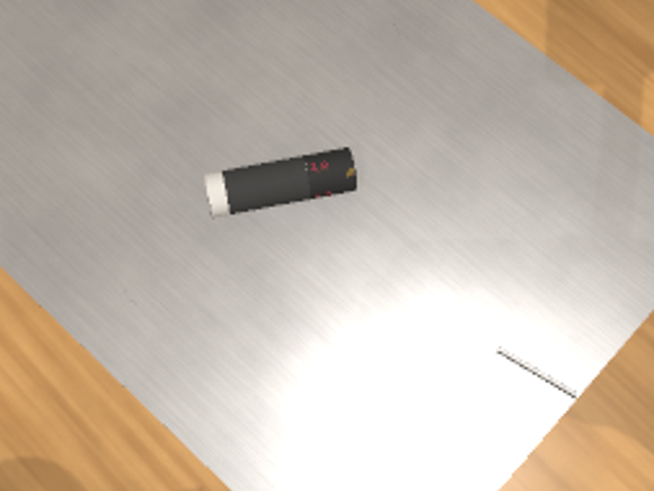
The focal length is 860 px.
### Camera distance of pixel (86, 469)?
About 374 mm.

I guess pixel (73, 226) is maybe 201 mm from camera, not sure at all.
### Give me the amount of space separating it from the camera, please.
About 413 mm.

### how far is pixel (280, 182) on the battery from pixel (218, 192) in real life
About 29 mm.

